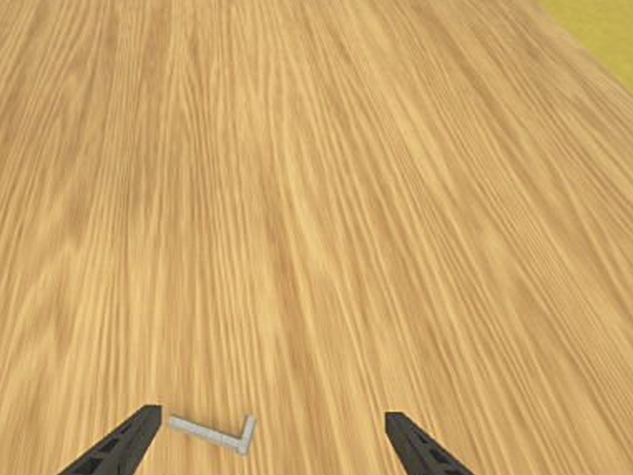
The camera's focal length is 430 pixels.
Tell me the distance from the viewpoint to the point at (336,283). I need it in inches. 14.4 inches
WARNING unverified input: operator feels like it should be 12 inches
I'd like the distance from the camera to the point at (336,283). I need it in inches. 14.4 inches
